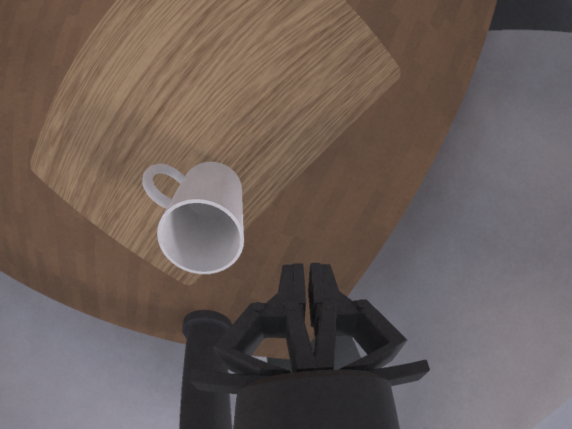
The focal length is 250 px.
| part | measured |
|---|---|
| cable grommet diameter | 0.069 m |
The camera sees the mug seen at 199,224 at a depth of 0.281 m.
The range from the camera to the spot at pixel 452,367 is 0.351 m.
